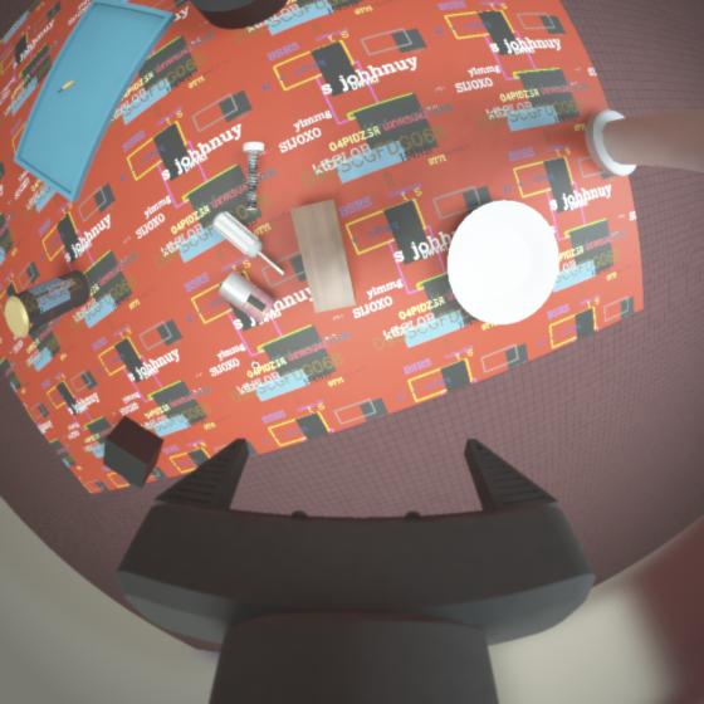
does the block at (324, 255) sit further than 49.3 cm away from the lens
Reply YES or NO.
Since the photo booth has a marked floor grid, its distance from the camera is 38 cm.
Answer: NO.
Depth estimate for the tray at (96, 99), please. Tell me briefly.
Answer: The tray at (96, 99) sits 31.4 cm from the camera.
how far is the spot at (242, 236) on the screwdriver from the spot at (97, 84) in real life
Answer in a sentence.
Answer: A string stretched from the spot at (242, 236) on the screwdriver to the spot at (97, 84) would measure 41 cm.
